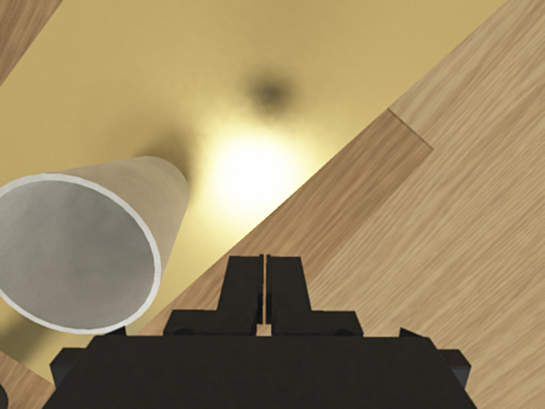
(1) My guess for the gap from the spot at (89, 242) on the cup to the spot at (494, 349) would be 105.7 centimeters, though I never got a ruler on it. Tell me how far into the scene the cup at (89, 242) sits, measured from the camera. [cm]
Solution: ~21.4 centimeters
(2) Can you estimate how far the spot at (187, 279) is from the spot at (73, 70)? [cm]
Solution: ~18.9 centimeters
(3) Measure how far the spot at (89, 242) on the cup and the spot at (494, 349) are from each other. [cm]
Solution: ~147.3 centimeters
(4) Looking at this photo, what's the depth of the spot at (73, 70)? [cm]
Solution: ~22.7 centimeters
